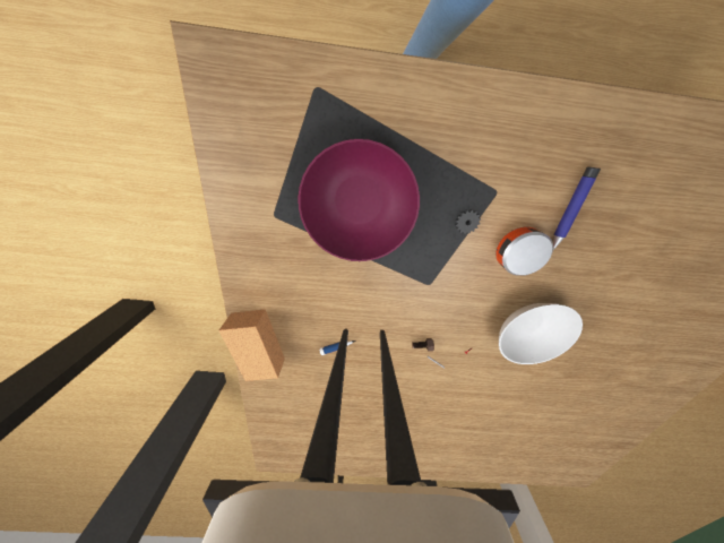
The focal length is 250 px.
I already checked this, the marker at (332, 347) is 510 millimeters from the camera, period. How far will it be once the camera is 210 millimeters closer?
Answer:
300 millimeters
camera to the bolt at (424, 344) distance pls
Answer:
506 millimeters
